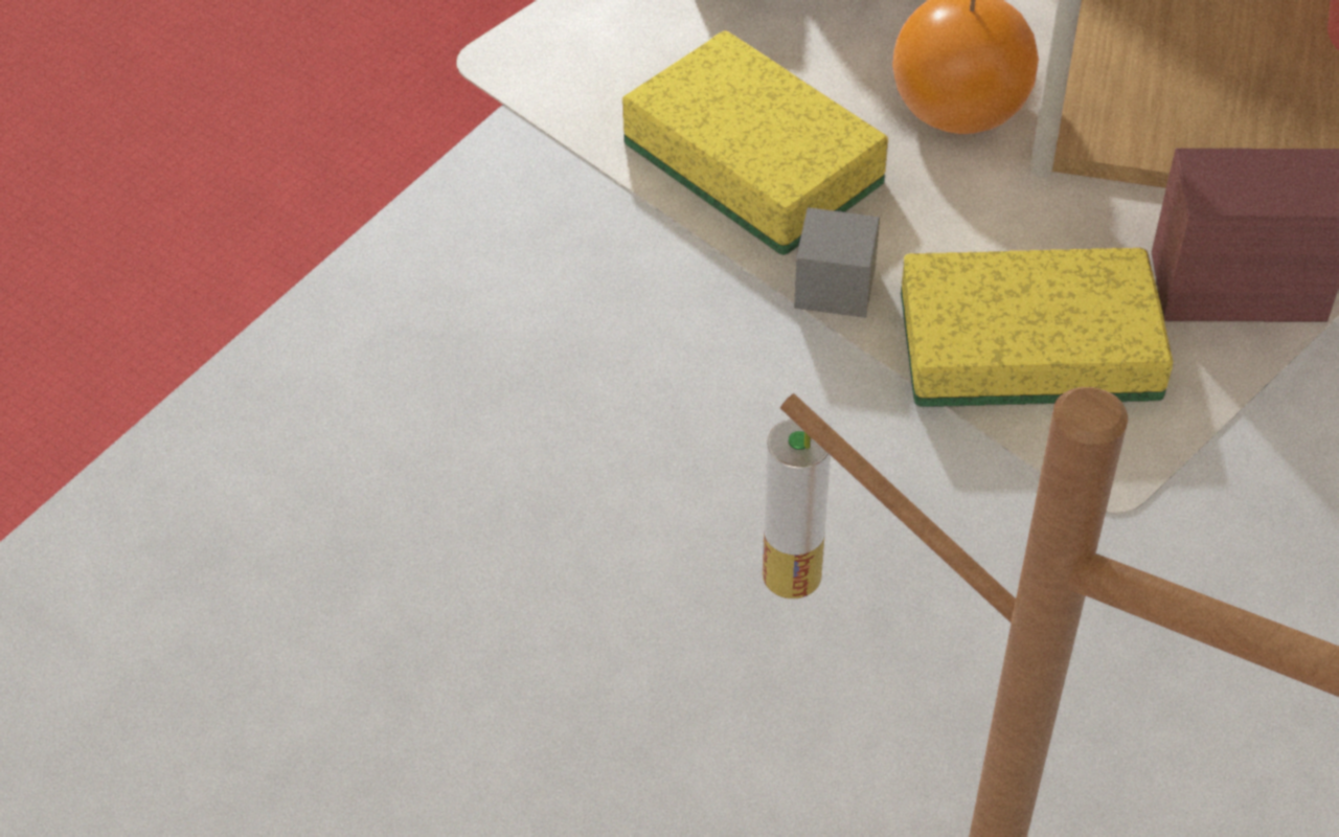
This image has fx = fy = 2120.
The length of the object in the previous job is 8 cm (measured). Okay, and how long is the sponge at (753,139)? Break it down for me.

Distance ≈ 102.7 cm
Edges: (660, 72), (850, 207)
Size in pixels = √((850 - 660)² + (207 - 72)²) = 233 px
Real size = distance · size in pixels / focal length = 102.7 · 233 / 2120 = 11.3 cm
